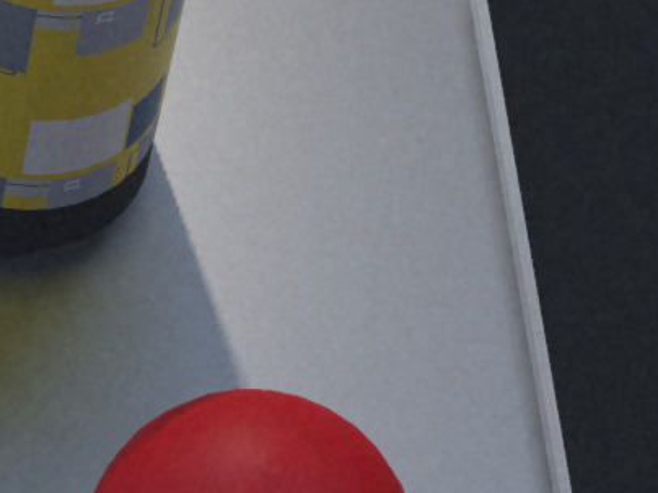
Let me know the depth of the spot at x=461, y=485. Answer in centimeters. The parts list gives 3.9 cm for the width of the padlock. ~111.1 cm.
